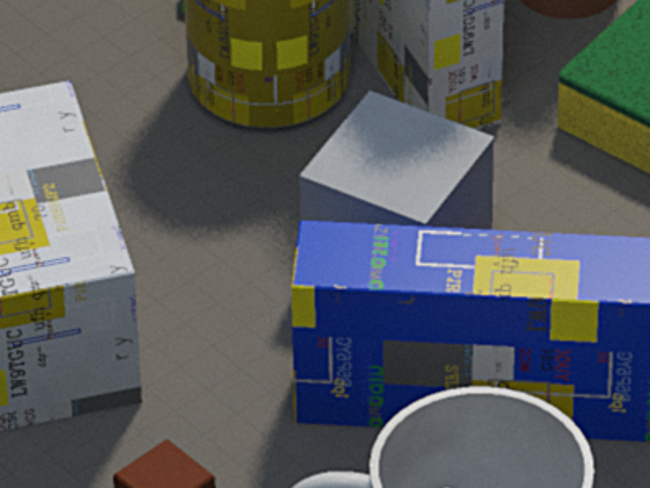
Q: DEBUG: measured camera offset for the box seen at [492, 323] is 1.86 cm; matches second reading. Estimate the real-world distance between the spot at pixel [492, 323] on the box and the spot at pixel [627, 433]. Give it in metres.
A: Just about 0.08 m.
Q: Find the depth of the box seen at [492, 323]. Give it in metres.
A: Roughly 1.86 m. The 1.86 cm figure must have the wrong number or unit.
